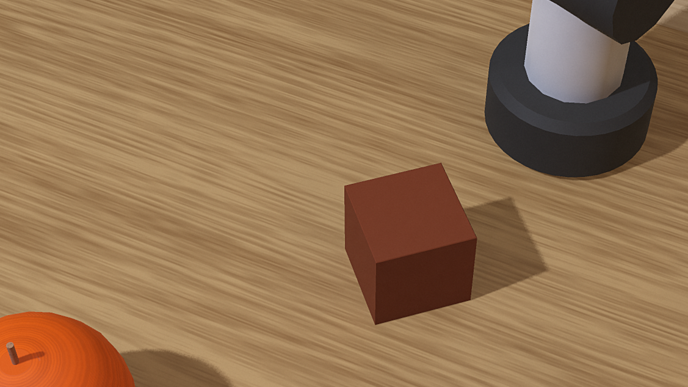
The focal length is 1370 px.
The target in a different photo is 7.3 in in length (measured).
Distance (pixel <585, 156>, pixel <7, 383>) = 10.6 in
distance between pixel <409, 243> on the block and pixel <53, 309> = 6 in
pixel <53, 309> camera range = 22.5 in
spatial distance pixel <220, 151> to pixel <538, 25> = 6.1 in
